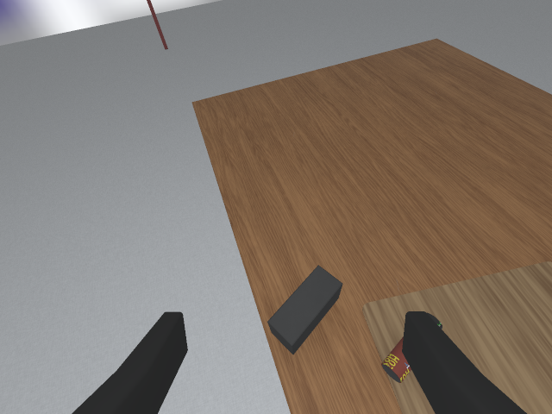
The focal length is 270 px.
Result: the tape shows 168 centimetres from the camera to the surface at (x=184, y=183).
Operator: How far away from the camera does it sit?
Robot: The depth is 168 centimetres.
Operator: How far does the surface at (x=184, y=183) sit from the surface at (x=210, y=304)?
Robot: I get 81 centimetres.
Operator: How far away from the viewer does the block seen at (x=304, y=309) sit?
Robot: That's 29 centimetres.
